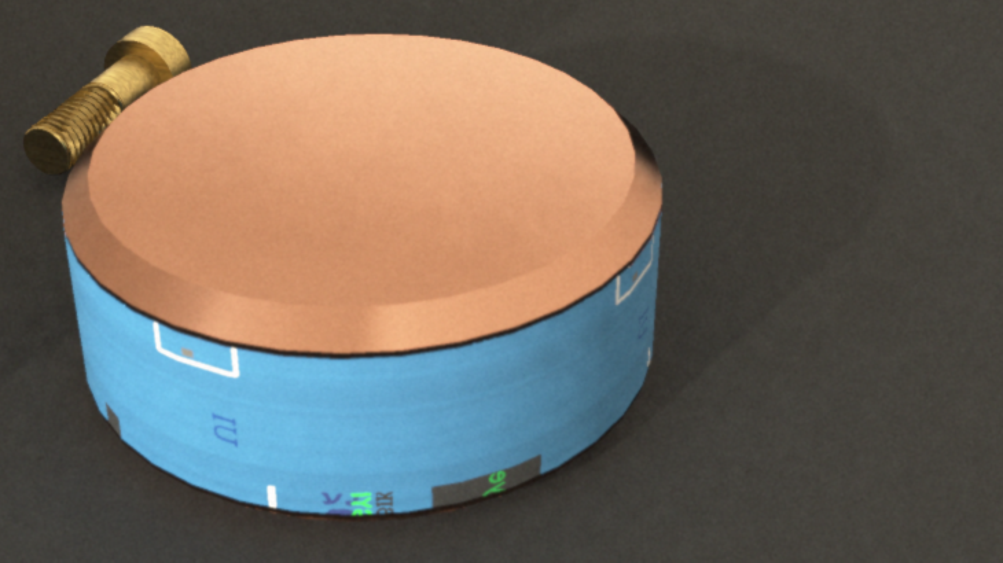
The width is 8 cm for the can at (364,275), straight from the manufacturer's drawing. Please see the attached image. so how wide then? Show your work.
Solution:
Physical span = 8.0 cm (your figure)
No estimate is needed, so the answer is 8.0 cm.
